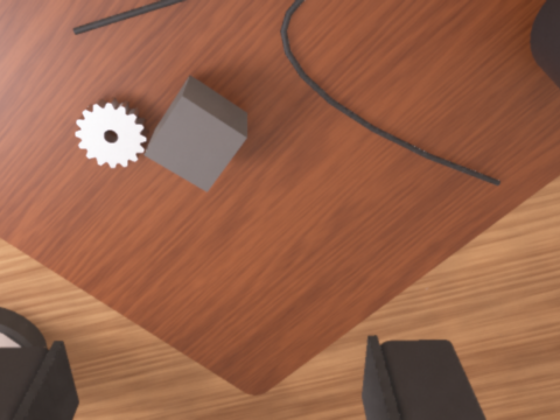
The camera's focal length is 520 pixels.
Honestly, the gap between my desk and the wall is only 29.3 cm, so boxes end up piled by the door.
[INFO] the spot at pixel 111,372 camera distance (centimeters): 46.2
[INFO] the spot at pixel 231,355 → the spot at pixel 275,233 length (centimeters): 13.2
